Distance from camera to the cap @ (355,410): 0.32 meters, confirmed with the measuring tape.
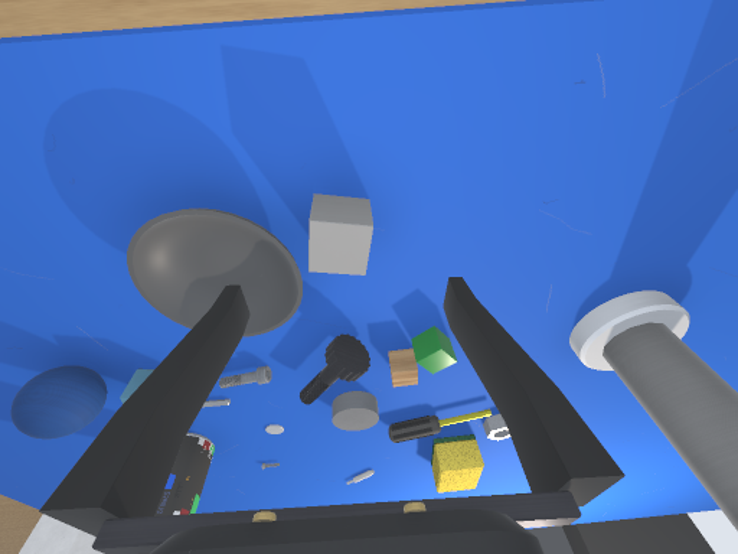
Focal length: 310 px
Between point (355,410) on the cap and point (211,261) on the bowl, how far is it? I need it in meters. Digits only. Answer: 0.21
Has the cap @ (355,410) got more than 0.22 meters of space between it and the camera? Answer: Yes.
